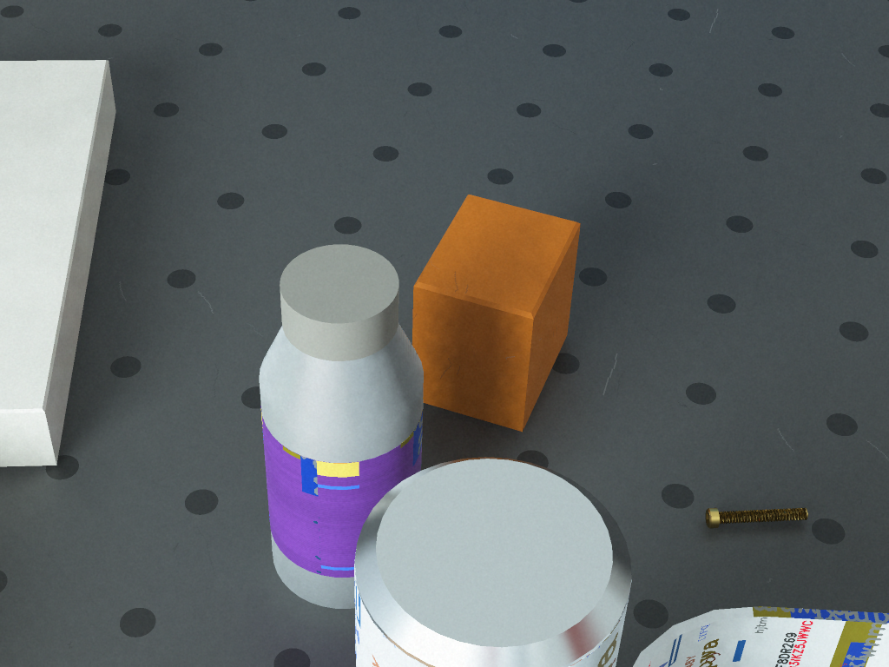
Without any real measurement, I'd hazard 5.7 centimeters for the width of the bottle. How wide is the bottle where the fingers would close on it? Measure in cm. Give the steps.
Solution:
Distance ≈ 40.1 cm
Endpoints: (262, 426), (422, 426)
Apparent size = 422 - 262 = 160 px
Focal length ≈ 1500 px
True size = distance * apparent size / focal length = 40.1 * 160 / 1500 = 4.3 cm
